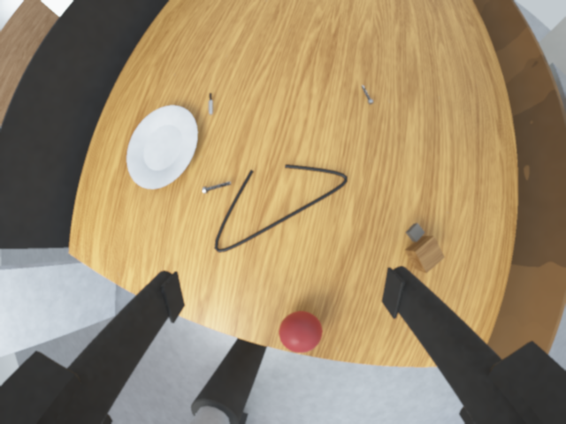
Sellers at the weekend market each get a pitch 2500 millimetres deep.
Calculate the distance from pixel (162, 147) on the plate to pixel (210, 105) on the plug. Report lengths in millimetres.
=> 106
